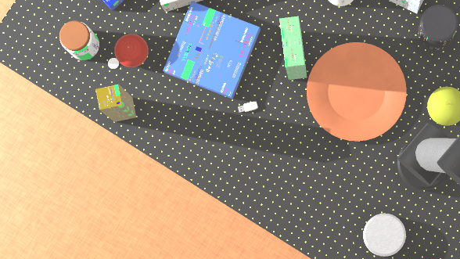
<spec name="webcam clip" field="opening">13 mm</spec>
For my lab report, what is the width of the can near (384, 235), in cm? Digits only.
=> 8
